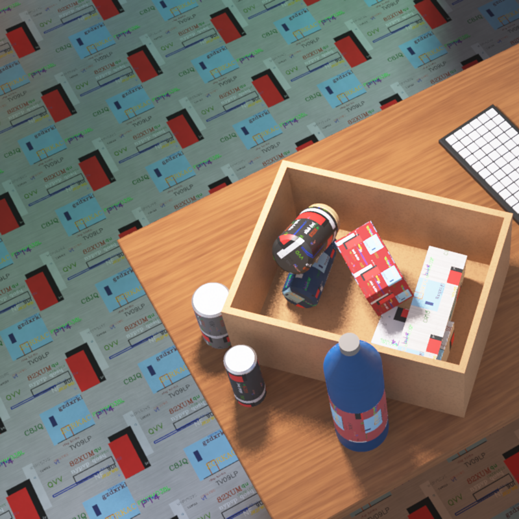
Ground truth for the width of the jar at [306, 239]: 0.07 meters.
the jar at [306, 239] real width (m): 0.07
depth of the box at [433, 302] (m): 2.3
